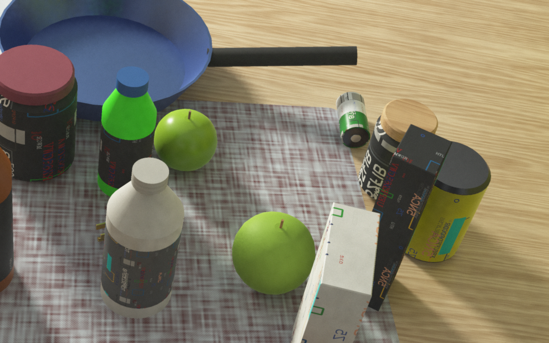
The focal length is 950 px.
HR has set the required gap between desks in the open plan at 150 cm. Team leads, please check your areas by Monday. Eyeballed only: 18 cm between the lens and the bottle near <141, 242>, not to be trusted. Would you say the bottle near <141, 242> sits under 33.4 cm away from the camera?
No
